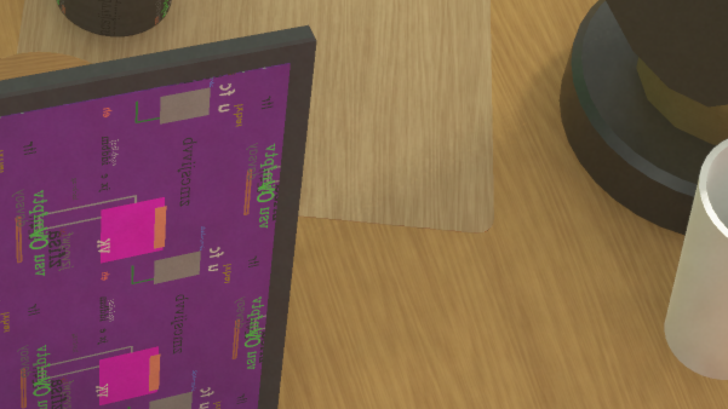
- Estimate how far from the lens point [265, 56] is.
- Roughly 75.5 cm from the viewpoint.
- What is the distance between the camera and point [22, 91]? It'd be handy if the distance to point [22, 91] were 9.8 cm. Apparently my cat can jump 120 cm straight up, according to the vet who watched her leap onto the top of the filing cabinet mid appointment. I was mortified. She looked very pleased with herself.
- Its depth is about 72.7 cm.
